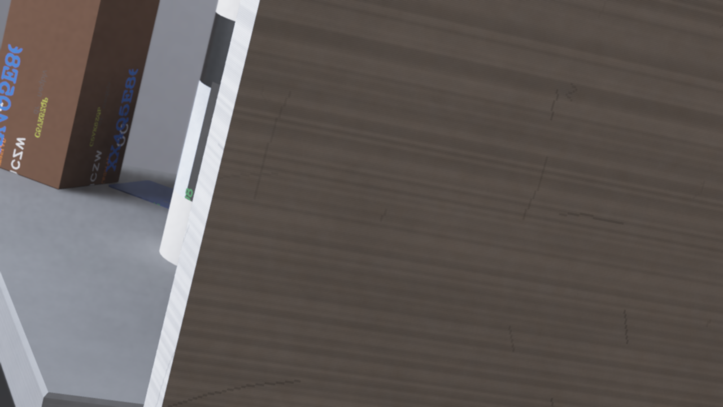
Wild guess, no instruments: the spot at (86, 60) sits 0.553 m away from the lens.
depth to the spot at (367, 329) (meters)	0.565
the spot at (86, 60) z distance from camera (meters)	1.123
